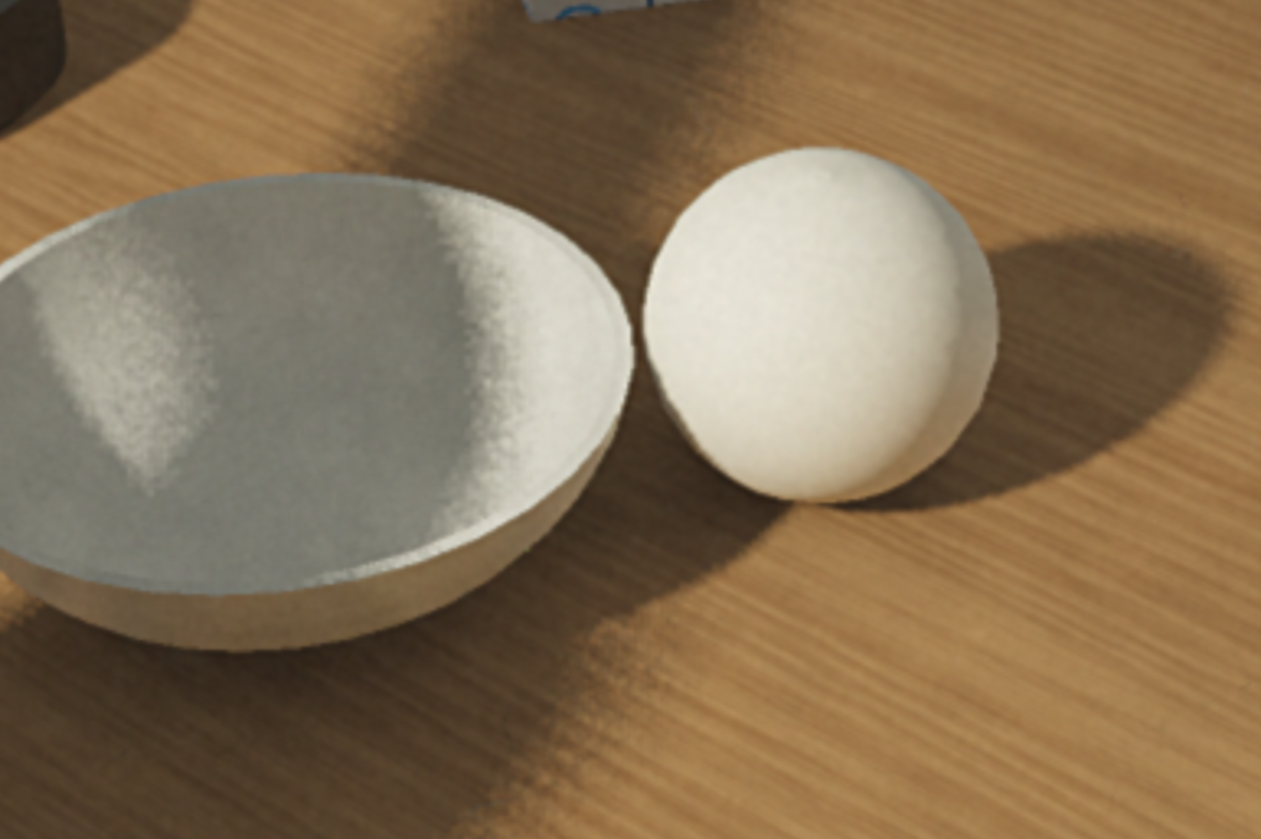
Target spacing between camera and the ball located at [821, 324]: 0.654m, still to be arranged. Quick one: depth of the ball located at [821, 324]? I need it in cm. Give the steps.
Actual span ≈ 6.4 cm
Opposite edges: (645, 324), (994, 324)
Span in the image = 994 - 645 = 349 px
Focal length ≈ 3270 px
Distance = focal length × actual span / span in the image = 3270 × 6.4 / 349 = 60.0 cm
